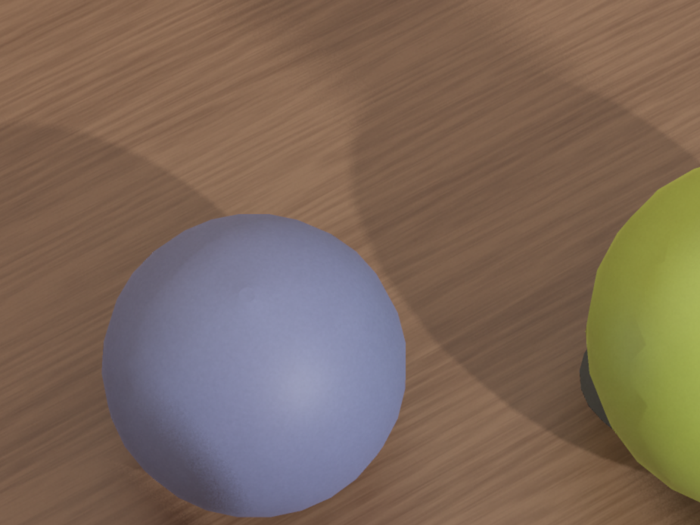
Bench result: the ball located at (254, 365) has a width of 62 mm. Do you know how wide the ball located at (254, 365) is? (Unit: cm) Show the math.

Real span = 6.2 cm (given)
So the width is 6.2 cm.
